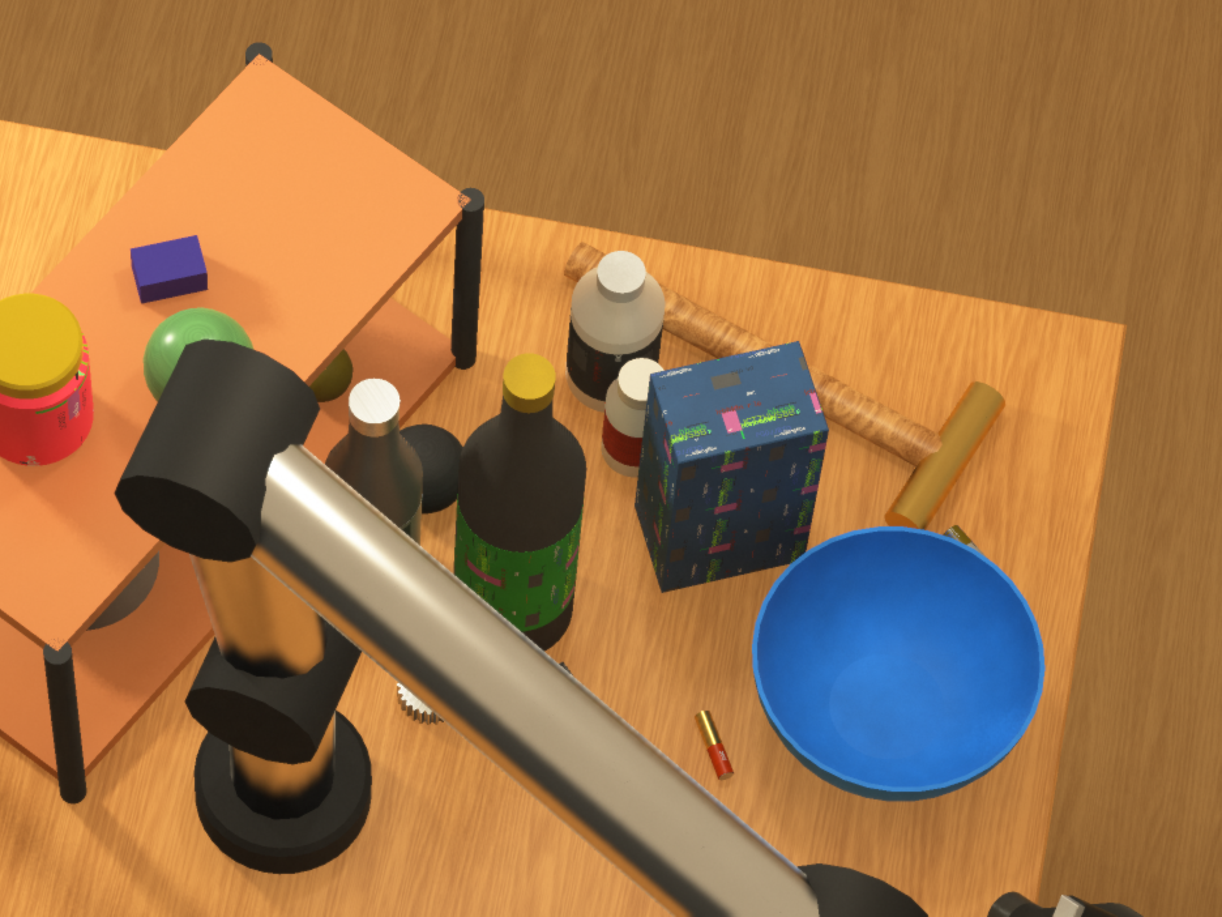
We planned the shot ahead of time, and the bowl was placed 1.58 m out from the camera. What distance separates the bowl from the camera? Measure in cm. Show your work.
Depth = 158.0 cm (from the question)
Answer: 158.0 cm
